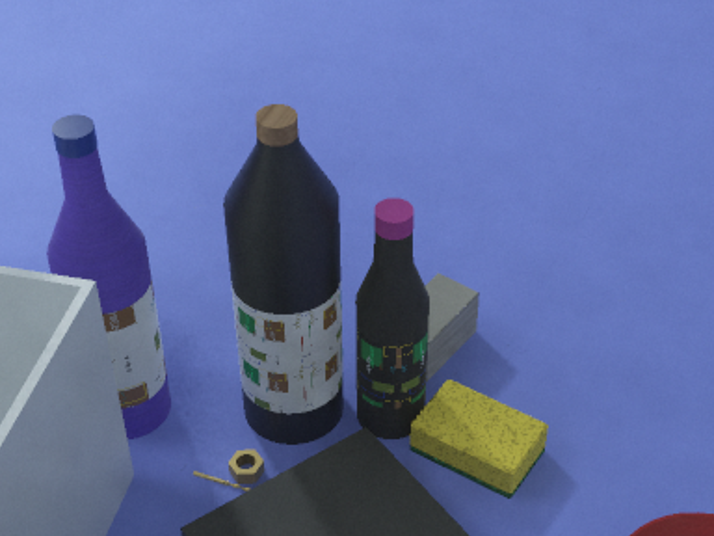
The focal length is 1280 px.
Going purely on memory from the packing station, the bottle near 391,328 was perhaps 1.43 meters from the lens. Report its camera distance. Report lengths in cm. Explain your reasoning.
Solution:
Actual span ≈ 5.8 cm
Endpoints: (356, 318), (428, 318)
Span in the image = 428 - 356 = 72 px
Depth = focal length · actual span / span in the image = 1280 · 5.8 / 72 = 103.1 cm
